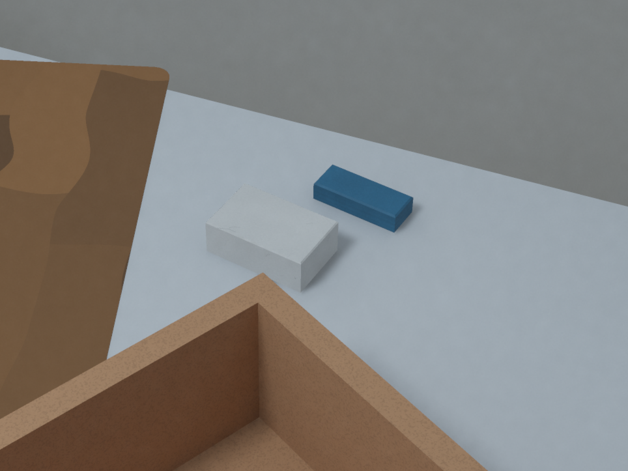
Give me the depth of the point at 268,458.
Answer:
0.586 m.
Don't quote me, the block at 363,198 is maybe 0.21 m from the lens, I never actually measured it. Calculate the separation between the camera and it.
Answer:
0.697 m.
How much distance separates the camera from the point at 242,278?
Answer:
0.67 m.
